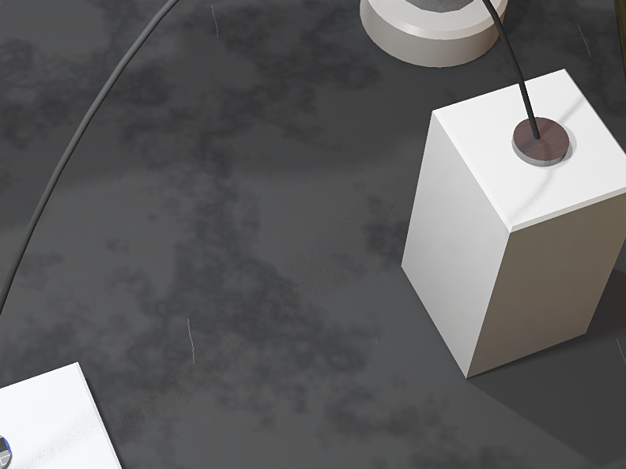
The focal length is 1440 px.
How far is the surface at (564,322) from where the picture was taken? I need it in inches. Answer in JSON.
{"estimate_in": 32.6}
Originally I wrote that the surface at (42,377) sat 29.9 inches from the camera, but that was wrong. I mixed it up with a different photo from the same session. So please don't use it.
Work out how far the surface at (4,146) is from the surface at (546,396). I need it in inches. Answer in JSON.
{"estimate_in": 14.6}
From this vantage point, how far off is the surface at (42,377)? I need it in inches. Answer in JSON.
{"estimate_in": 30.9}
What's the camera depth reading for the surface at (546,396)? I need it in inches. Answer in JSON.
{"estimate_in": 32.7}
